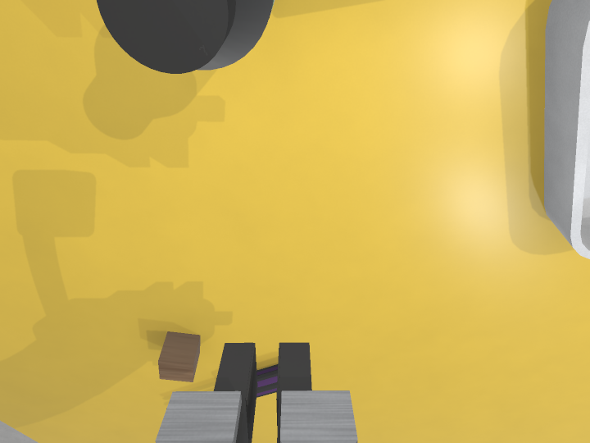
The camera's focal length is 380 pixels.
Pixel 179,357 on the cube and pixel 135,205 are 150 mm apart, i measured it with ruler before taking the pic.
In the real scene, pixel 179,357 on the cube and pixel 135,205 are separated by 150 mm, point to point.
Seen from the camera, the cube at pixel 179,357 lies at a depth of 338 mm.
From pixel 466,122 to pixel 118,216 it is 235 mm.
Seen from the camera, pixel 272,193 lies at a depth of 256 mm.
